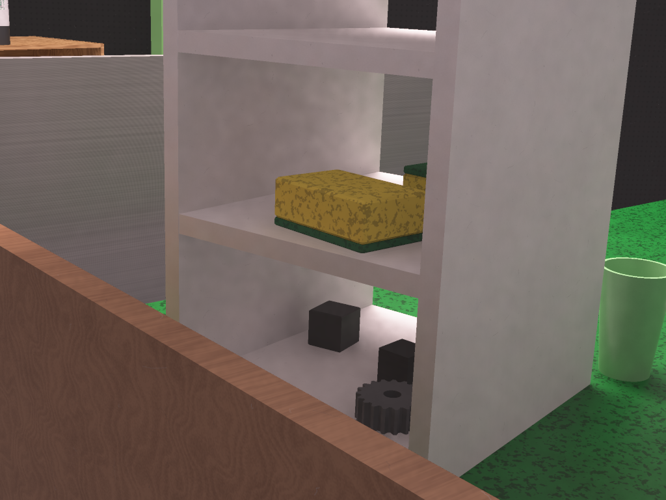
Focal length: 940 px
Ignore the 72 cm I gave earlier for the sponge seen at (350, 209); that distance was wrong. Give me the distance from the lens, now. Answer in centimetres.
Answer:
About 64.7 cm.
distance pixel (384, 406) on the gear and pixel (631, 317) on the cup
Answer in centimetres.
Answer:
About 26.7 cm.
